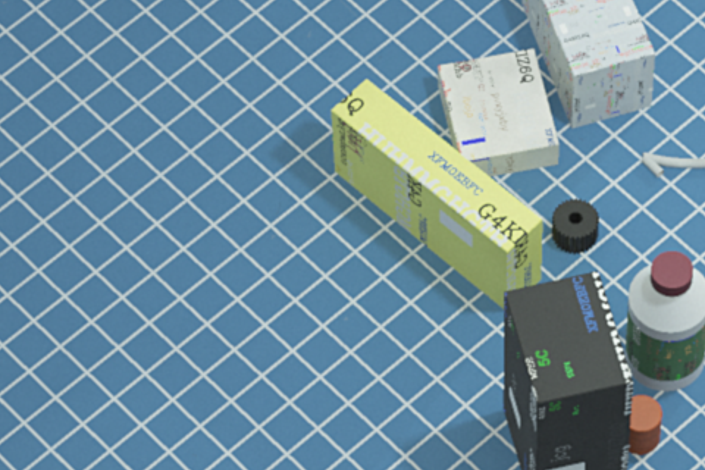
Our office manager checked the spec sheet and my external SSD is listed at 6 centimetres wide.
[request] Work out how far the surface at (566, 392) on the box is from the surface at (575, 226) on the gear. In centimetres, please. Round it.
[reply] ~26 centimetres.
